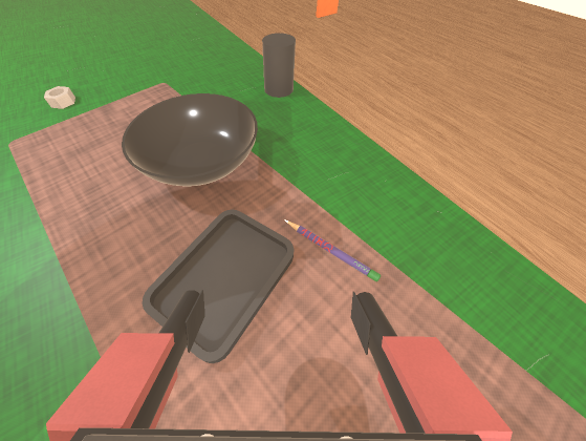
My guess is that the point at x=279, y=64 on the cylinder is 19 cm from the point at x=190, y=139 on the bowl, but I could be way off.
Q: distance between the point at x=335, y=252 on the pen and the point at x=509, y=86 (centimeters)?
267.1 centimetres.
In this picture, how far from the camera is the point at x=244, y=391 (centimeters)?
19.3 centimetres.
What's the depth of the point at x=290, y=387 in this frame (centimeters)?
19.6 centimetres.
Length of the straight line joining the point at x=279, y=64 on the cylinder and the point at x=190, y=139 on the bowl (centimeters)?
16.6 centimetres.
